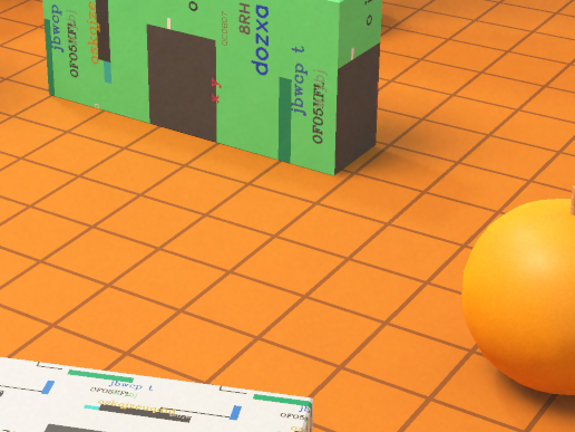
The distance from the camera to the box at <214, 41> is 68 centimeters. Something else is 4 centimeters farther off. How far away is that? 72 centimeters
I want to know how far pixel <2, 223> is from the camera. roughly 63 centimeters
